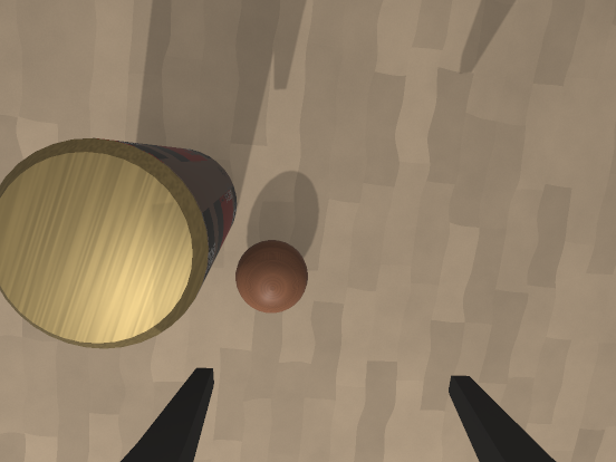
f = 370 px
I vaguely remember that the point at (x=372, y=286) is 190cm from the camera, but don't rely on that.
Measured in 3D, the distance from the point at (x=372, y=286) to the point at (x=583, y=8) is 21.6cm.
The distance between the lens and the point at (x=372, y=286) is 24.9cm.
